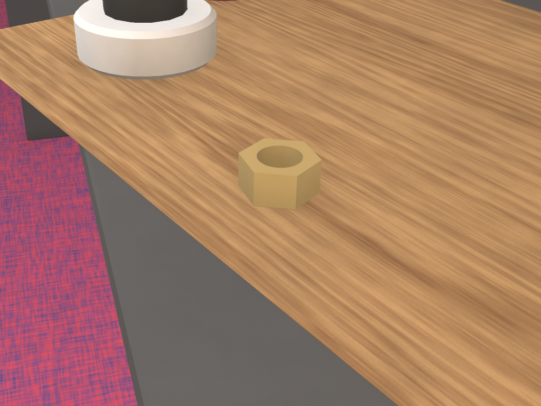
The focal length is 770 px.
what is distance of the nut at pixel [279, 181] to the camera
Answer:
approximately 39.1 centimetres
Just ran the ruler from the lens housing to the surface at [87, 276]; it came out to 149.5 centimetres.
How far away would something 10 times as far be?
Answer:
1495 centimetres
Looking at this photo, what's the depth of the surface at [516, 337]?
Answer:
approximately 32 centimetres
